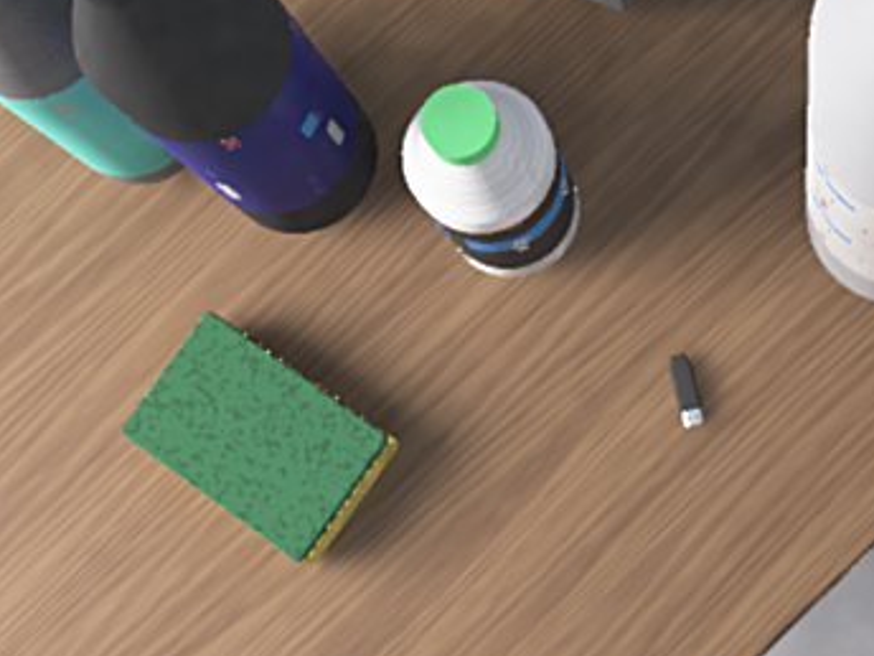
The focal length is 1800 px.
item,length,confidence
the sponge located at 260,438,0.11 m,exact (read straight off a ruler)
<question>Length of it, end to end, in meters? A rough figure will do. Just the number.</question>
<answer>0.11</answer>
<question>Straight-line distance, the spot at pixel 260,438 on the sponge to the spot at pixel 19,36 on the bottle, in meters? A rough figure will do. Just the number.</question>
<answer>0.21</answer>
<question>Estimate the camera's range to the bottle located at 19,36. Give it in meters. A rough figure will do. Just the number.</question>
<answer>0.71</answer>
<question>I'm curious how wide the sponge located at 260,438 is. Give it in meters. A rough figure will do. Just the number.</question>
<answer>0.07</answer>
